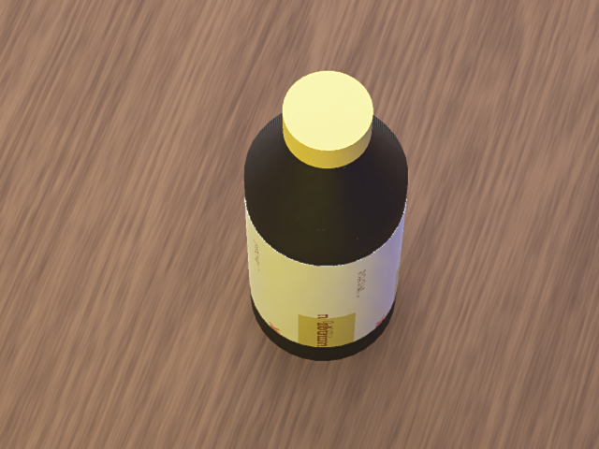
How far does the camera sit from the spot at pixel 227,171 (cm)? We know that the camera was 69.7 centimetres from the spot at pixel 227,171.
The camera is separated from the spot at pixel 227,171 by 69.7 centimetres.
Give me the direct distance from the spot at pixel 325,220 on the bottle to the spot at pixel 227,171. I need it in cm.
In the real scene, the spot at pixel 325,220 on the bottle and the spot at pixel 227,171 are separated by 12.1 centimetres, point to point.
